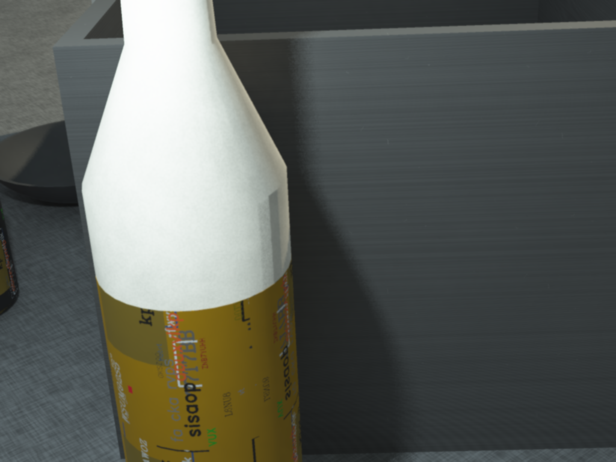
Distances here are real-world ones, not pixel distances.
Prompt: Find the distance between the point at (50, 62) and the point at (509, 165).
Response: About 867 mm.

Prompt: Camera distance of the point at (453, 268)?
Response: Roughly 433 mm from the viewpoint.

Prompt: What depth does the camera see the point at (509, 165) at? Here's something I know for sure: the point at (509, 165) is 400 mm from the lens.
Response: The answer is 400 mm.

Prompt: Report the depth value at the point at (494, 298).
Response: That's 430 mm.

